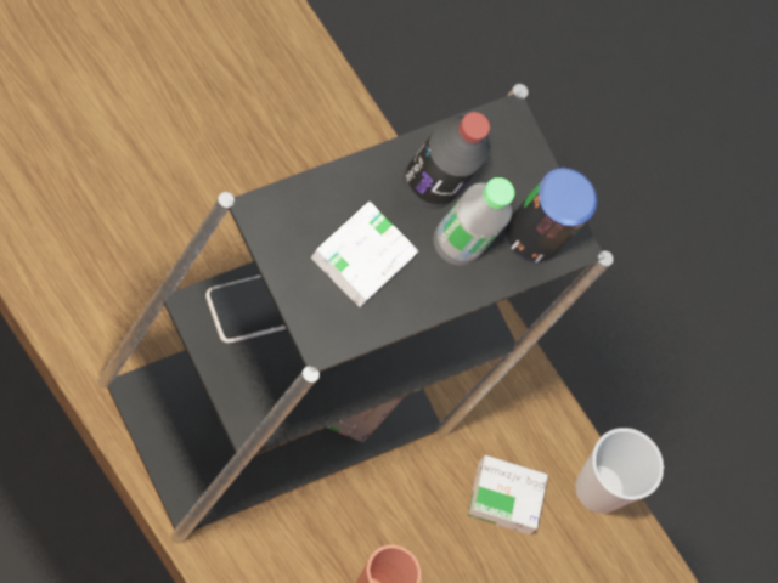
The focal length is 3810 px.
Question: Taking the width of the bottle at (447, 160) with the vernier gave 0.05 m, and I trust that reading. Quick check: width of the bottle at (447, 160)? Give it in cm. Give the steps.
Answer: Real size ≈ 5.0 cm (given)
No estimate is needed, so the answer is 5.0 cm.
